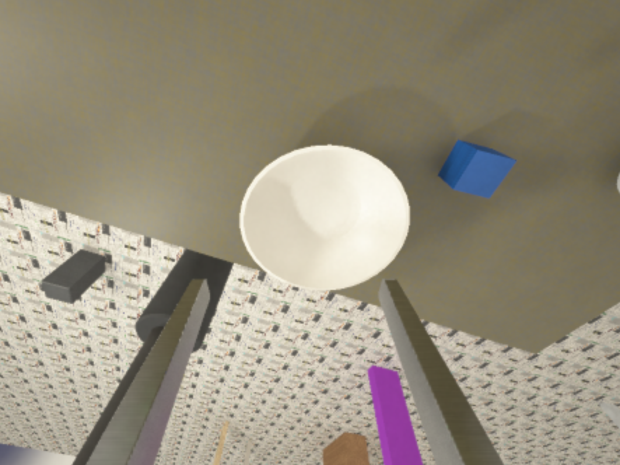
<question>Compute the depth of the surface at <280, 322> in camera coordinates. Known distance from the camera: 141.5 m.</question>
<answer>That 141.5 m doesn't fit this picture. I'd estimate 141.5 cm.</answer>
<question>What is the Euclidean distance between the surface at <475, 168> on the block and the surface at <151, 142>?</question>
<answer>25.5 cm.</answer>
